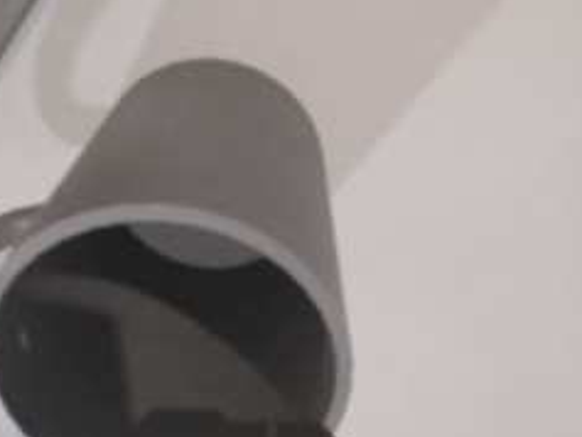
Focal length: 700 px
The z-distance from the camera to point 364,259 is 0.237 m.
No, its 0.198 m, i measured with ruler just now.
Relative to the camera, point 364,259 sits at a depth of 0.198 m.
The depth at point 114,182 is 0.104 m.
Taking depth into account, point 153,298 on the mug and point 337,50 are 0.076 m apart.
